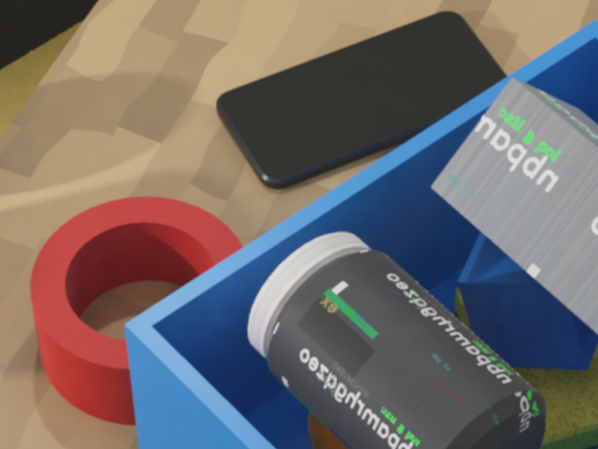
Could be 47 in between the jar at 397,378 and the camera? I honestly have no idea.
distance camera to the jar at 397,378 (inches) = 43
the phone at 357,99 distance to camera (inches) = 55
